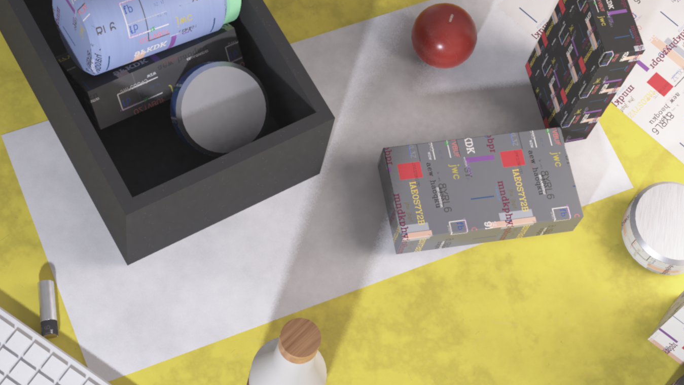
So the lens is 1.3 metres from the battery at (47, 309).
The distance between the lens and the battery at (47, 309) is 1.3 metres.
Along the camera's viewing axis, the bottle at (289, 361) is 1.094 metres out.
